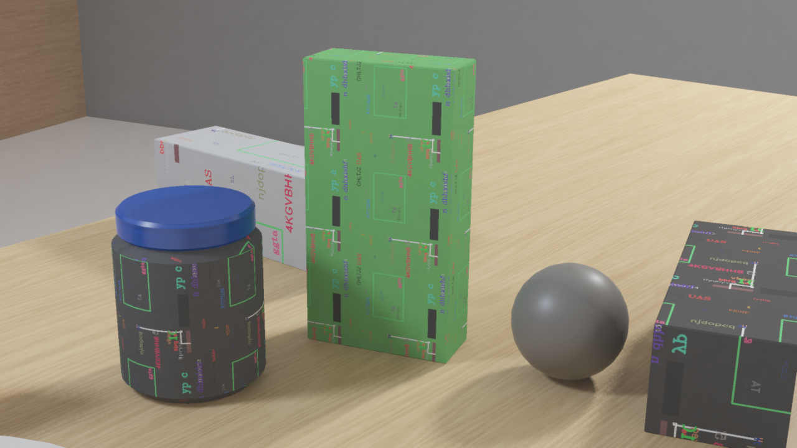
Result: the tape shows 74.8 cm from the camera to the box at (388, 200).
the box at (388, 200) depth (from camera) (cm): 74.8
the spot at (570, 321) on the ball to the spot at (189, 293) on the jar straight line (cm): 24.7
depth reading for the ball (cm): 70.4
